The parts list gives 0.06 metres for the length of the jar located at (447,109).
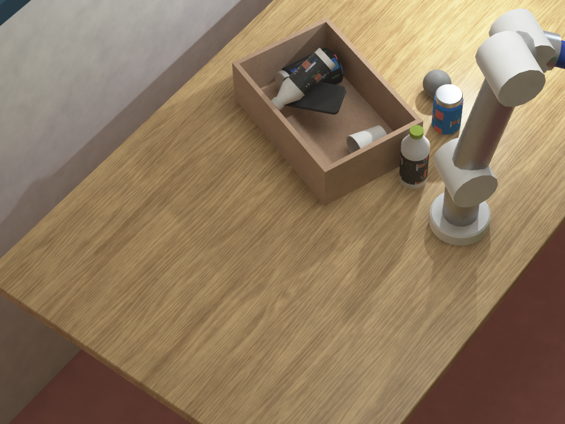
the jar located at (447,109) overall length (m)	0.06
